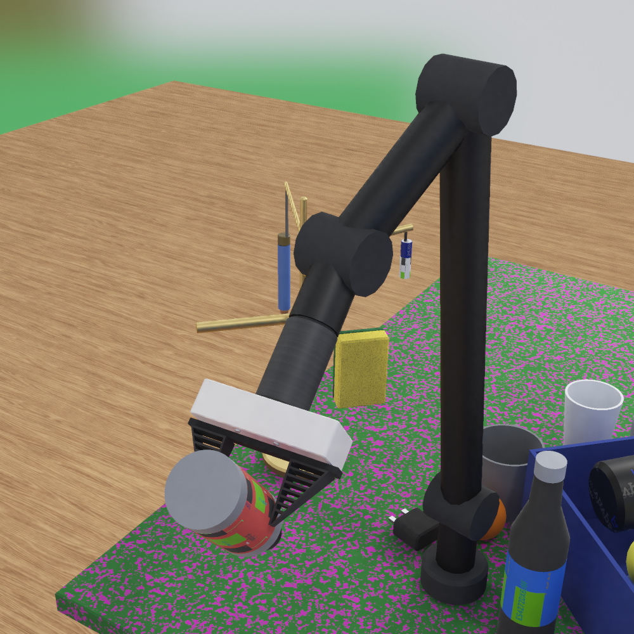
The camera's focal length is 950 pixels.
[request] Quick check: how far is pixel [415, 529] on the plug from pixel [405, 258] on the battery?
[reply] 334 millimeters
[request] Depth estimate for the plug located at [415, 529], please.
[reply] 1149 millimeters
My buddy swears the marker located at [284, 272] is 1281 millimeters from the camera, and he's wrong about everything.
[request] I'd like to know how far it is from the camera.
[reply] 1290 millimeters
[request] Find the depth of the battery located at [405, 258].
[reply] 1209 millimeters
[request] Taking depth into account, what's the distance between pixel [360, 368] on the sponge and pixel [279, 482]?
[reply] 294 millimeters
